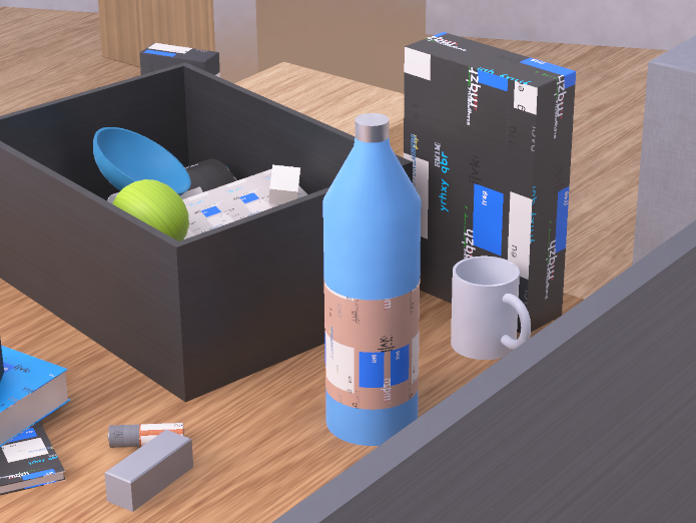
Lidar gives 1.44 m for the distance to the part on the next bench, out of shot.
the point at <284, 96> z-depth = 3.47 m
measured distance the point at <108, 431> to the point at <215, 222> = 0.31 m
